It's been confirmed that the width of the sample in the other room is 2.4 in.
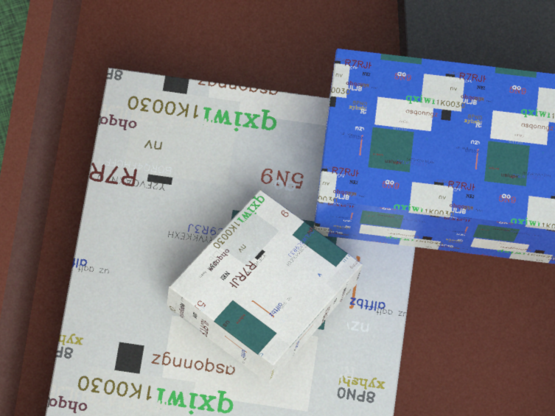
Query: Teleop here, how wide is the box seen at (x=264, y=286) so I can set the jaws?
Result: I'd put it at 3.1 in.
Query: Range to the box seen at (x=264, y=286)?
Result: 42.8 in.
